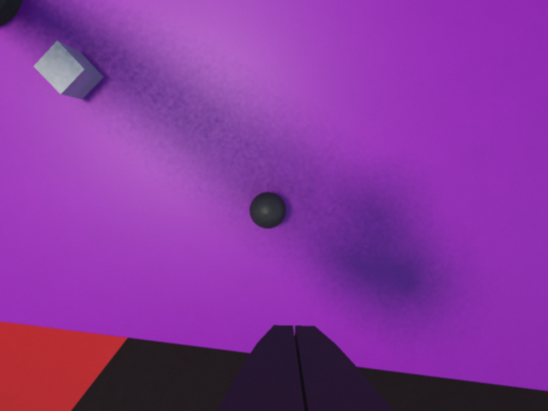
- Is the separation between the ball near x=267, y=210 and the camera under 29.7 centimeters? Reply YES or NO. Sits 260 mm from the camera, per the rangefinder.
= YES.
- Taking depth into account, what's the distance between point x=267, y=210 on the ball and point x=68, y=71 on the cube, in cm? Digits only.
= 18.8
